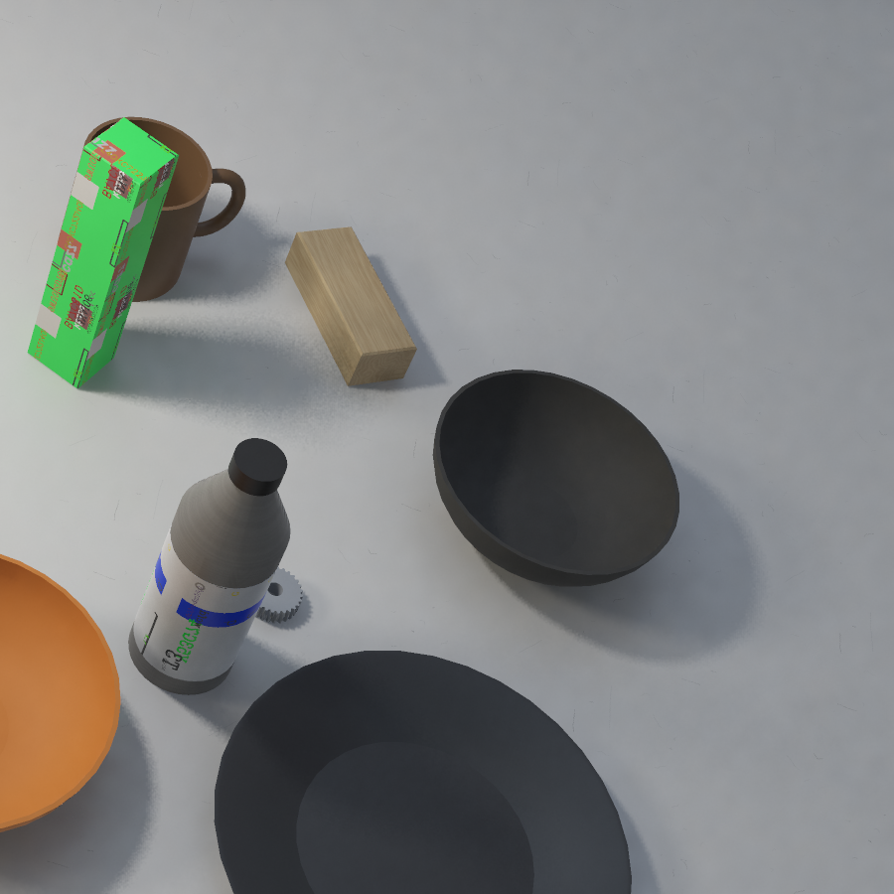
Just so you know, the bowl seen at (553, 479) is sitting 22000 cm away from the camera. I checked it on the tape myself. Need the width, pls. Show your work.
22000 cm can't be right, so I'll go by the picture.
Depth: about 141.9 cm
Edges: (461, 388), (639, 566)
Apparent size = sqrt((639 - 461)^2 + (566 - 388)^2) = 252 px
Focal length: about 2150 px
Actual size = depth * apparent size / focal length = 141.9 * 252 / 2150 = 16.6 cm
